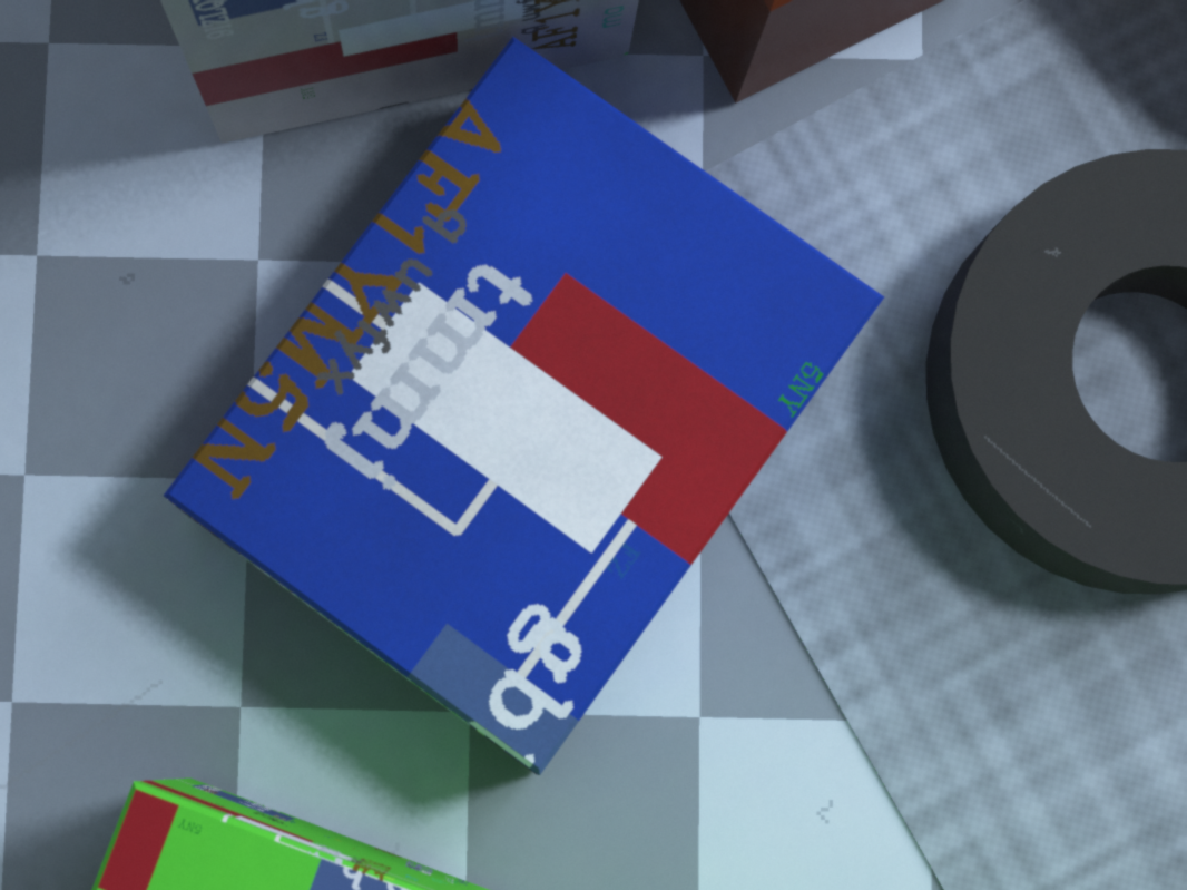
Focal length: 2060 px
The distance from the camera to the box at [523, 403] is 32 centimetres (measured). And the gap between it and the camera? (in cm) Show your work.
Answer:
Distance ~ 32.0 cm (as stated)
Answer: 32.0 cm
